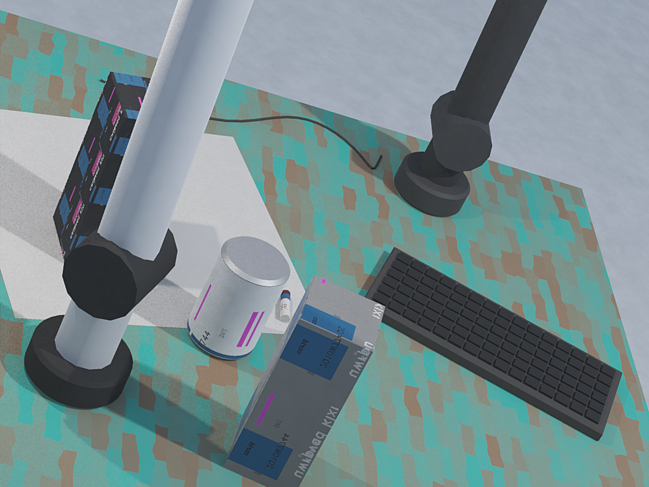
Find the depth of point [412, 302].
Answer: 2.03 meters.
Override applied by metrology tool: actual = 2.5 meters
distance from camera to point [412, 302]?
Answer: 2.5 meters.
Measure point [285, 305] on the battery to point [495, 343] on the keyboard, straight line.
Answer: 0.31 meters.
